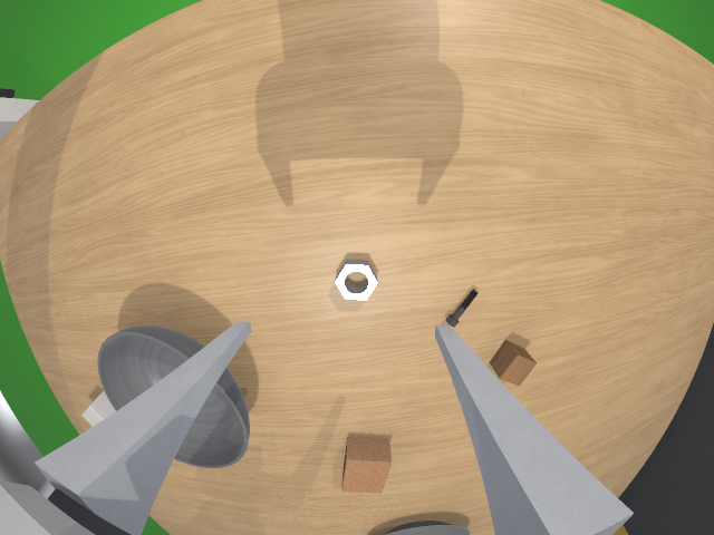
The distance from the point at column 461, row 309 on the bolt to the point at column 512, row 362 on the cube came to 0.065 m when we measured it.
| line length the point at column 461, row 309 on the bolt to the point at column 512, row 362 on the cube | 0.065 m. |
